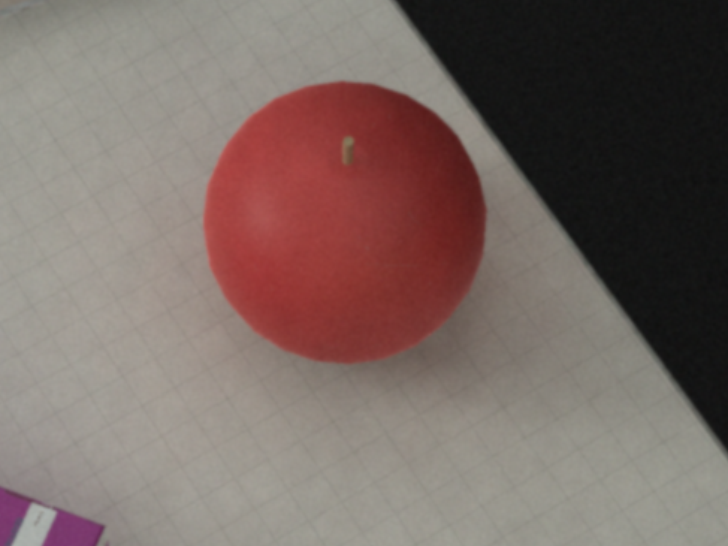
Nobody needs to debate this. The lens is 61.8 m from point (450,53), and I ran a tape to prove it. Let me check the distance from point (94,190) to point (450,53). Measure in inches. 30.1 in
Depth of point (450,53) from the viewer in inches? It looks closer to 61.8 in, so I'd double-check that 61.8 m.
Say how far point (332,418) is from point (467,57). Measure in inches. 30.5 in
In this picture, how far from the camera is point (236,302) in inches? 30.3 in
